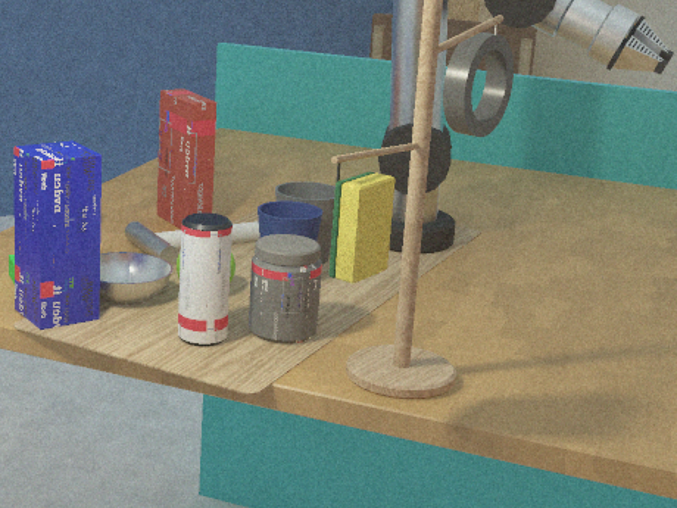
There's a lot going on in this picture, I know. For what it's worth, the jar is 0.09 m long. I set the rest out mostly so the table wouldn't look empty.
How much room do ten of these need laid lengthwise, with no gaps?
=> 0.9 m
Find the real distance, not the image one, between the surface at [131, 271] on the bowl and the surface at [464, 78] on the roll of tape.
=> 0.37 m
